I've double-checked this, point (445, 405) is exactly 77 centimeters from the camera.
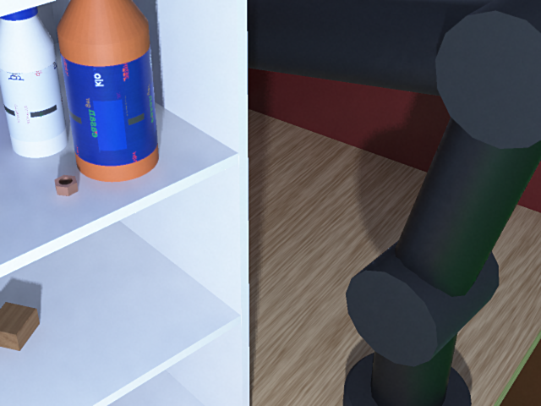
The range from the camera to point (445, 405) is 77 centimeters.
